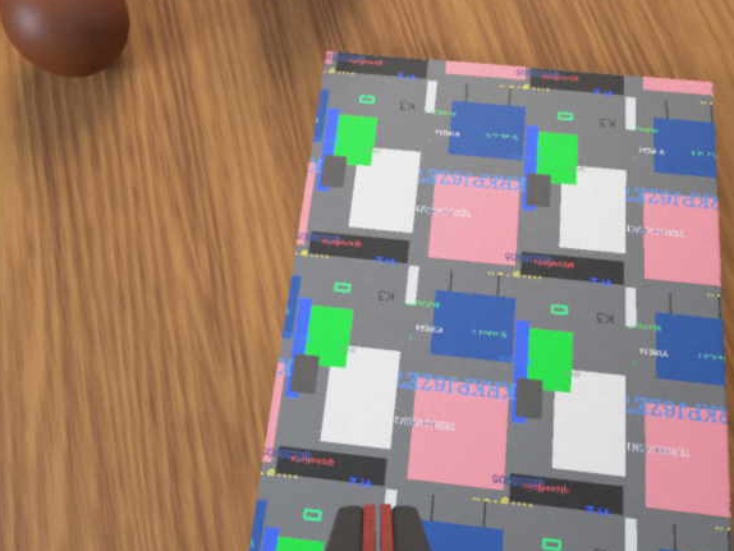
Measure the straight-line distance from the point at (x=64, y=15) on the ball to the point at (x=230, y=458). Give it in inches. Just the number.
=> 6
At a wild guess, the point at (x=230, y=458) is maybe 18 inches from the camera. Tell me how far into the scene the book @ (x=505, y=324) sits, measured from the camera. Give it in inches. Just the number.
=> 8
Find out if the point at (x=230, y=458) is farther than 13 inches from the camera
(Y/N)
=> N
